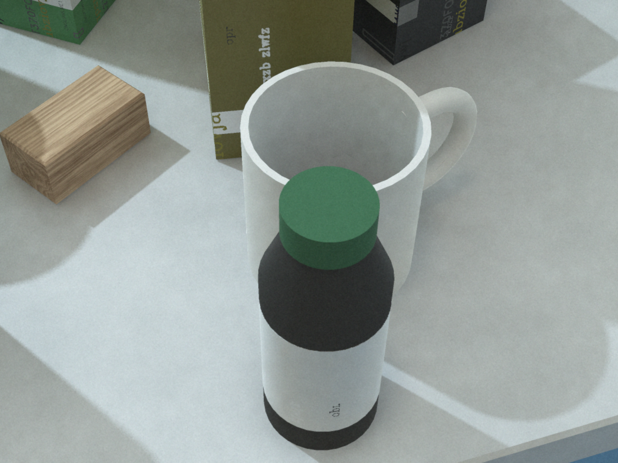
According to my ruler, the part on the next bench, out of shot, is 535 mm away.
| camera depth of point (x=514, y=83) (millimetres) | 494 |
